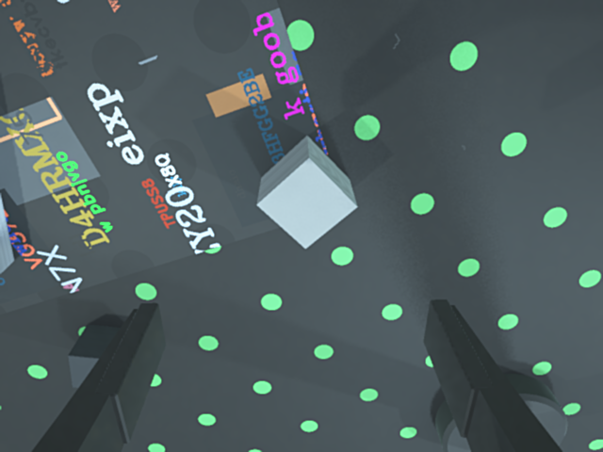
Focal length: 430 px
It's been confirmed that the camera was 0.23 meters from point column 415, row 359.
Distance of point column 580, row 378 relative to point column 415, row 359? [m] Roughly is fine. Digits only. 0.1
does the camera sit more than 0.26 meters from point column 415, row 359 no
